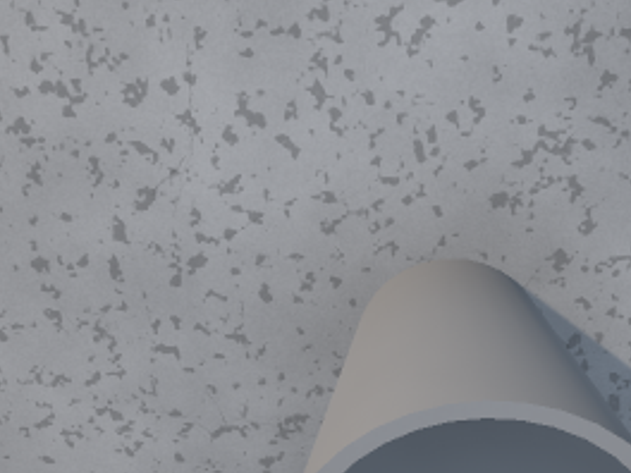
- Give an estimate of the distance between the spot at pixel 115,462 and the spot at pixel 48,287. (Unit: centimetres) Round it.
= 5
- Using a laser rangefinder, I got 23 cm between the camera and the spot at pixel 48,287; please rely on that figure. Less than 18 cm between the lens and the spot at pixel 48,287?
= No.
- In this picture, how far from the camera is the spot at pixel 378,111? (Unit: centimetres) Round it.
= 21
